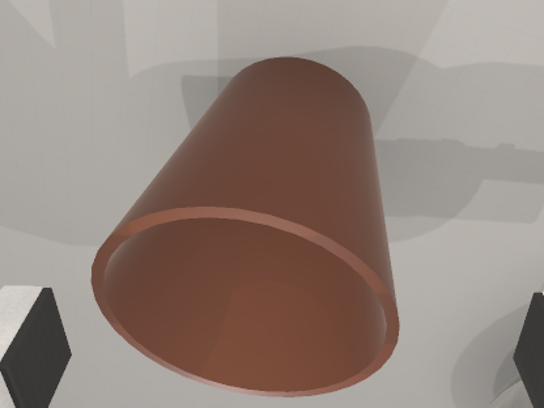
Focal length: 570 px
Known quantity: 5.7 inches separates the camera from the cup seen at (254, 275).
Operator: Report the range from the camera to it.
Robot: Depth: 5.7 inches.
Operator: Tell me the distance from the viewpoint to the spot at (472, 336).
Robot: That's 7.9 inches.
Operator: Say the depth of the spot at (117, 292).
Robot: 4.5 inches from the camera.
